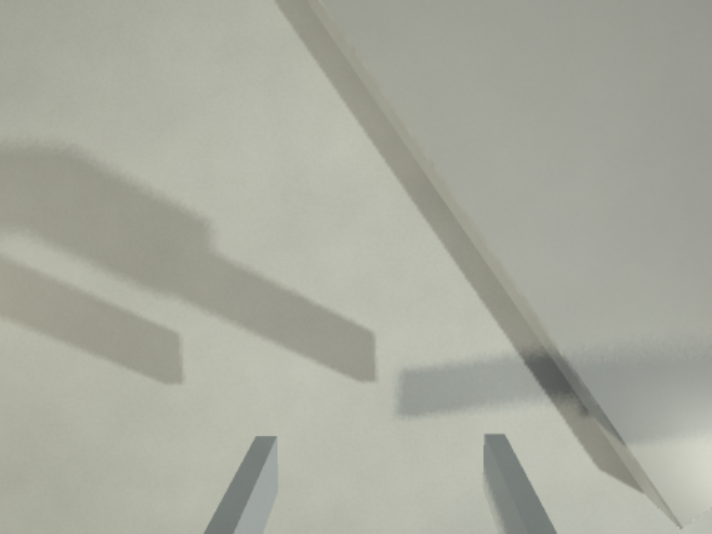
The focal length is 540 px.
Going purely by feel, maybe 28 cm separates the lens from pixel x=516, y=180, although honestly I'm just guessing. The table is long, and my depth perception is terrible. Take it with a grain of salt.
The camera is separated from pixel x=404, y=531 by 18.2 cm.
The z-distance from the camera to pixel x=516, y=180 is 15.1 cm.
